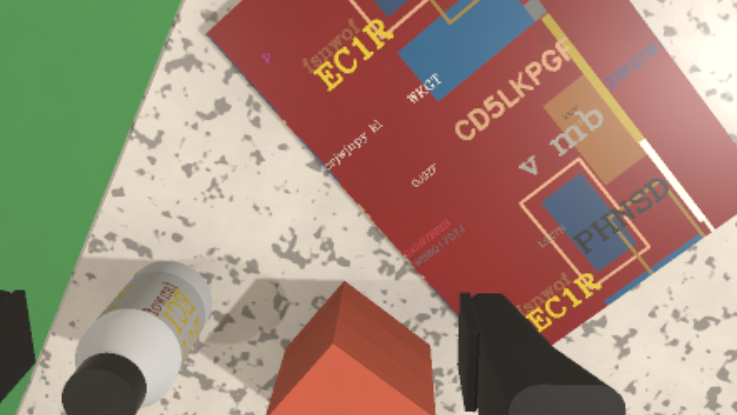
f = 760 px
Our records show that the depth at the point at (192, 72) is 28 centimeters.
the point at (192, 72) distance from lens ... 28 centimeters
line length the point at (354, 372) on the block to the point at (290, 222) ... 6.9 centimeters
